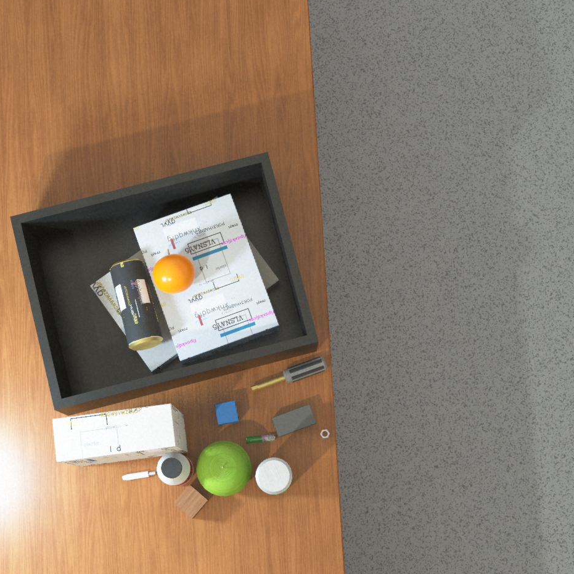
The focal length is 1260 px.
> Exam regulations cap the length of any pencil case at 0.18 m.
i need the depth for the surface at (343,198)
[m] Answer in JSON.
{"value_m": 2.65}
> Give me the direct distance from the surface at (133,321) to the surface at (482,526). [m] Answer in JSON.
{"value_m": 1}
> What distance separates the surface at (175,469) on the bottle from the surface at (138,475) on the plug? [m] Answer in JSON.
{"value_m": 0.12}
